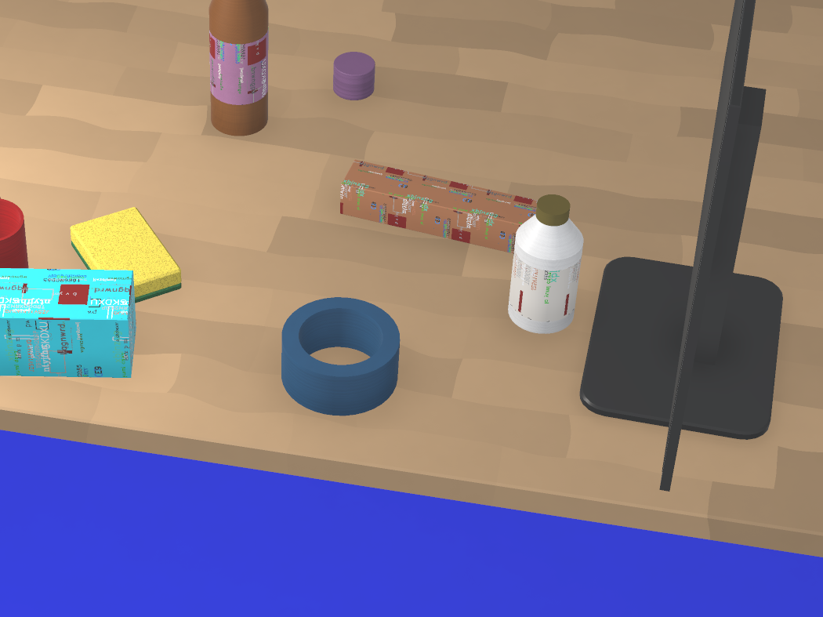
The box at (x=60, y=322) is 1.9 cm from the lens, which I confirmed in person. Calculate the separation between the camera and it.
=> 1.9 cm can't be right. It looks like about 1.89 meters.
